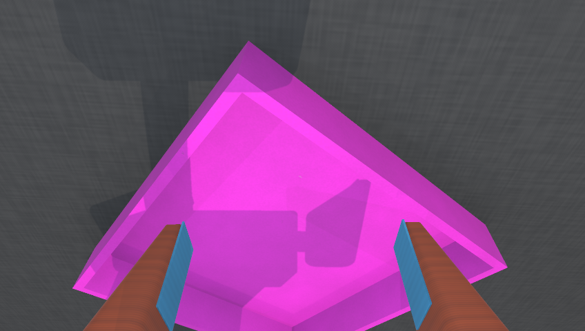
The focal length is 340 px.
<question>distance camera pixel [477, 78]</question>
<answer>108 millimetres.</answer>
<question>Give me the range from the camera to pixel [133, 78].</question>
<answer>111 millimetres.</answer>
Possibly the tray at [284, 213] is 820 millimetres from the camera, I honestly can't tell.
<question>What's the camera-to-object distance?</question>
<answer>147 millimetres.</answer>
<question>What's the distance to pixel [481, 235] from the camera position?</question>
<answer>139 millimetres.</answer>
